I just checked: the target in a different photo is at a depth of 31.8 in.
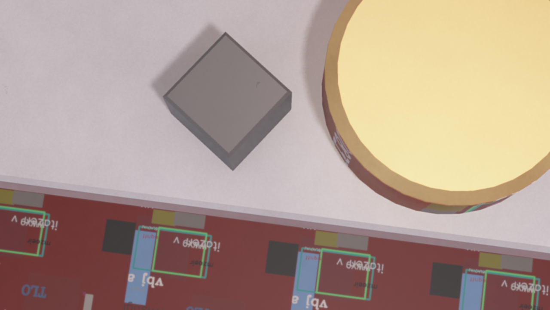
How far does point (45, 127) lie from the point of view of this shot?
That's 15.2 in.
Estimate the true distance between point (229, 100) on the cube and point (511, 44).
About 3.7 in.
